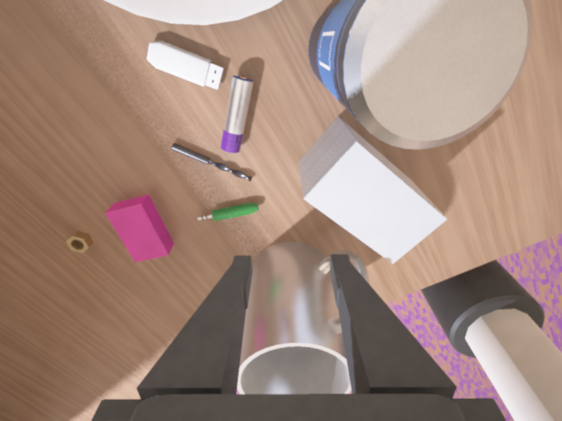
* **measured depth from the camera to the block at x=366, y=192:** 18.6 cm
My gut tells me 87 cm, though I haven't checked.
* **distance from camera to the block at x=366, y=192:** 18.6 cm
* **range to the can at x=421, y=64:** 8.7 cm
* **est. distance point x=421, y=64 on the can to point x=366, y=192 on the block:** 10.4 cm
